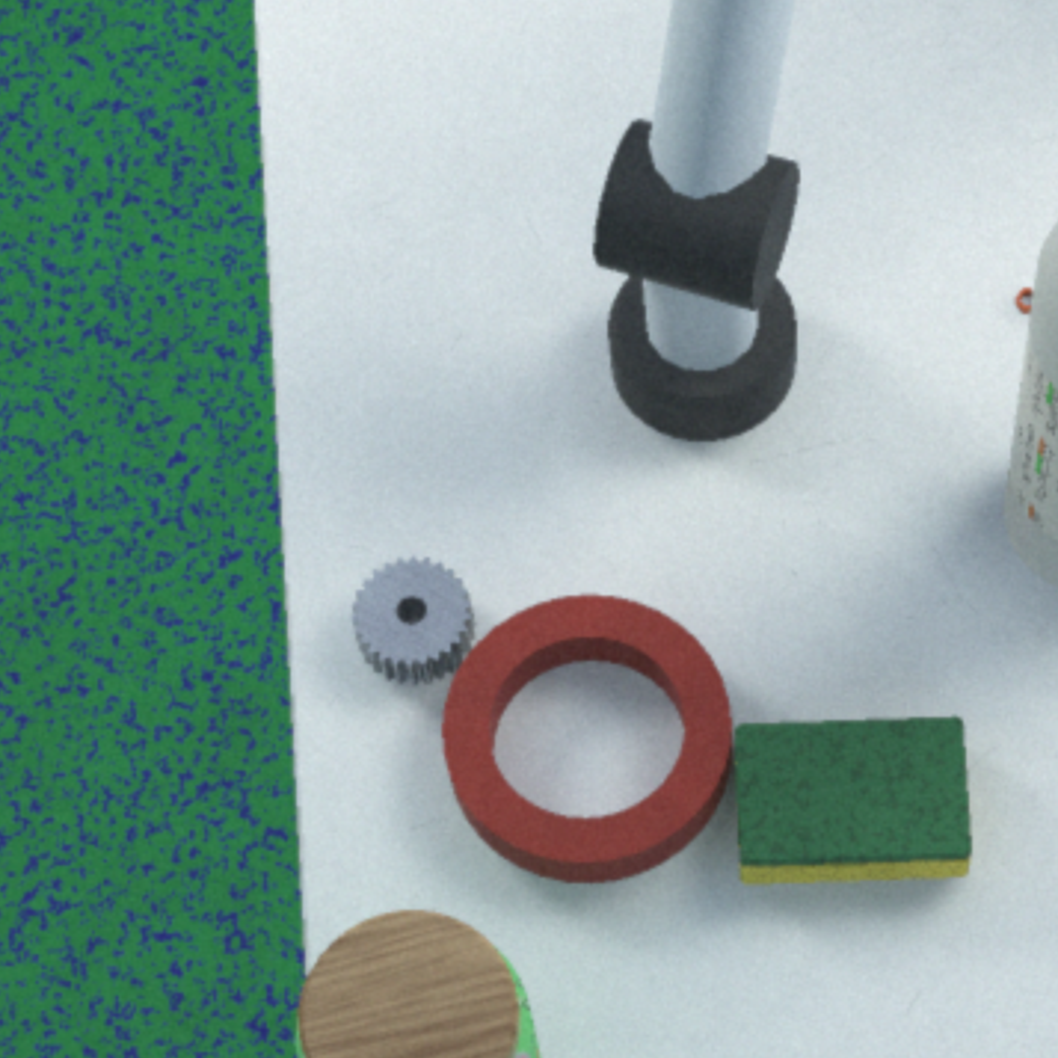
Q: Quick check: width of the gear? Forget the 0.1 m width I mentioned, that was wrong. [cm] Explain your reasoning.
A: Distance ~ 128.3 cm
Endpoints: (354, 622), (472, 622)
Apparent size = 472 - 354 = 118 px
Focal length ~ 3250 px
Physical size = distance * apparent size / focal length = 128.3 * 118 / 3250 = 4.7 cm
